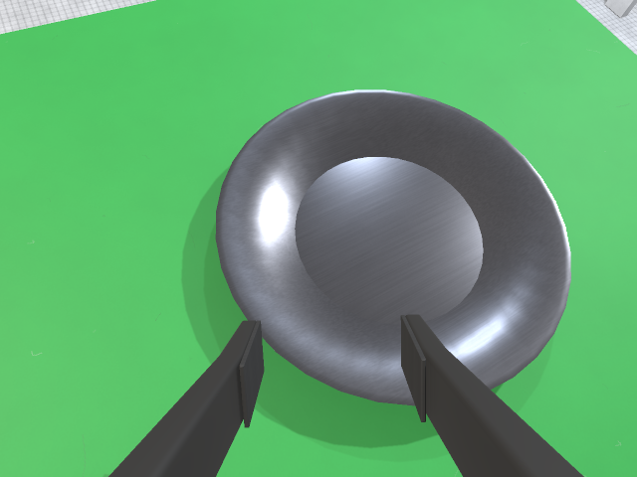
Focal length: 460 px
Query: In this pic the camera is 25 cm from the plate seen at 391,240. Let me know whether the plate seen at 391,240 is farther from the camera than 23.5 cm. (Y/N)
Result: Y
